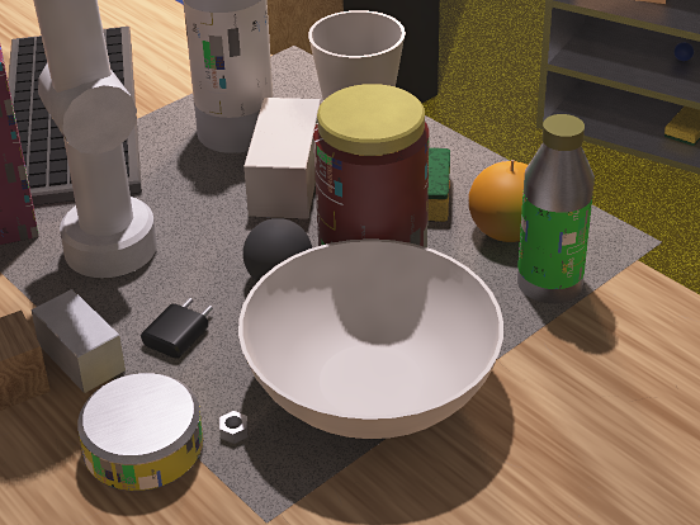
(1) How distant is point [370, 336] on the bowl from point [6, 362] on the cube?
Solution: 0.273 m
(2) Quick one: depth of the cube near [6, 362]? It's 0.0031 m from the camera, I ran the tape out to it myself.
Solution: Roughly 0.901 m. The 0.0031 m figure must have the wrong number or unit.
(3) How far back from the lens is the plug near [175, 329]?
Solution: 0.966 m
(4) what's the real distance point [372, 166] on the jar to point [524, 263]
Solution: 0.154 m
